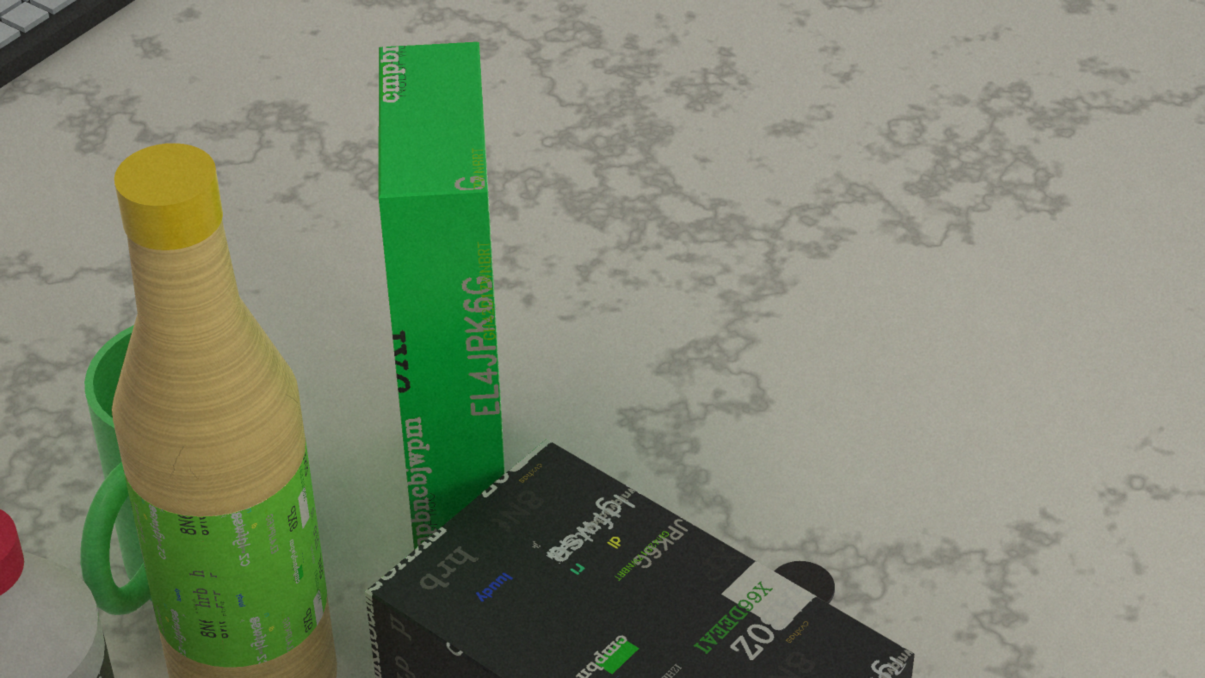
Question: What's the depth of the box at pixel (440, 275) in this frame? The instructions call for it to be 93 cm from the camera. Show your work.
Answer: Physical size ≈ 3.5 cm
Endpoints: (389, 298), (493, 292)
Apparent size = √((493 - 389)² + (298 - 292)²) = 104 px
Focal length ≈ 2320 px
Depth = focal length × physical size / apparent size = 2320 × 3.5 / 104 = 78.1 cm
